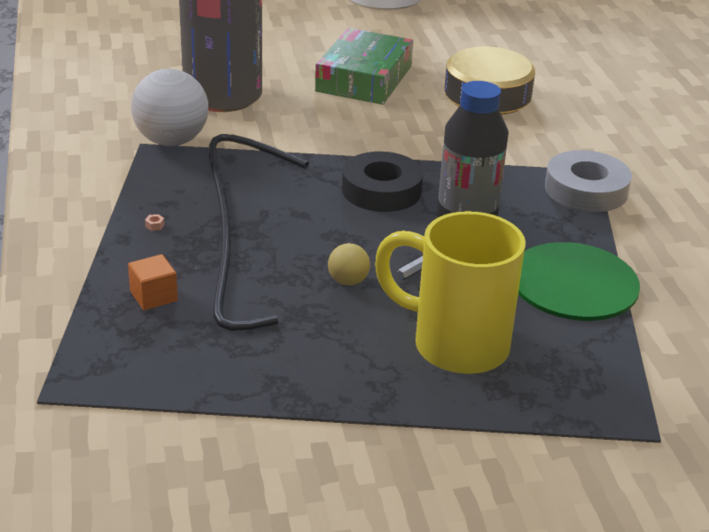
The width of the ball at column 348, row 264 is 1.2 inches.
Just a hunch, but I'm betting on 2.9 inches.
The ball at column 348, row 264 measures 1.2 inches across.
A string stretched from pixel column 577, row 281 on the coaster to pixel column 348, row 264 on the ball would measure 6.9 inches.
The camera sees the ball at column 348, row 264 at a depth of 34.8 inches.
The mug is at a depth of 31 inches.
